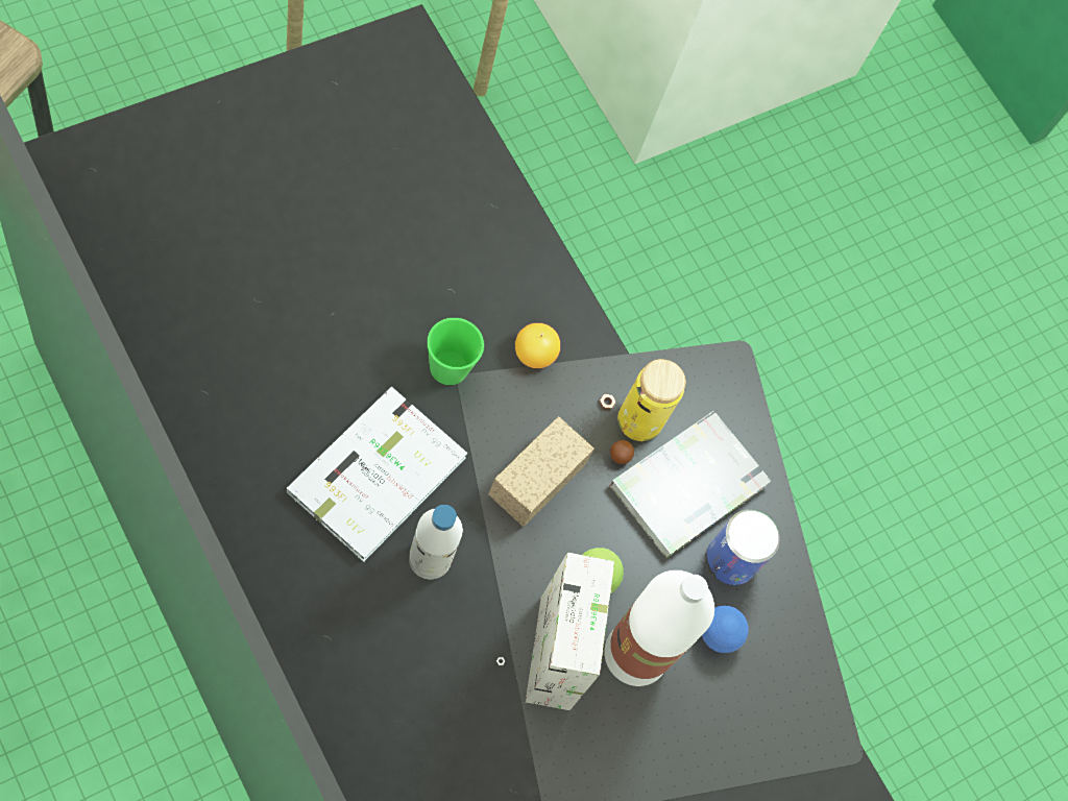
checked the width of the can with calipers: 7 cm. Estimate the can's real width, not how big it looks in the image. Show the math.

Actual size ≈ 7.0 cm (from the question)
So the width is 7.0 cm.
